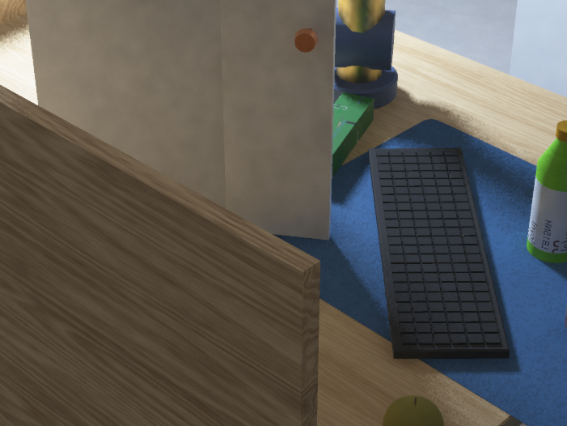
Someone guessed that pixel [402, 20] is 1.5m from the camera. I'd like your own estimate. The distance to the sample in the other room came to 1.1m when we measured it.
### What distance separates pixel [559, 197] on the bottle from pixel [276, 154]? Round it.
I get 0.3m.

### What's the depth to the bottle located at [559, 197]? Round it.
1.6m or so.

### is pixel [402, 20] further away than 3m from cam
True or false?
true

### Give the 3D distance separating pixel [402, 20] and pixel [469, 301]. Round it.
I'd say 2.2m.

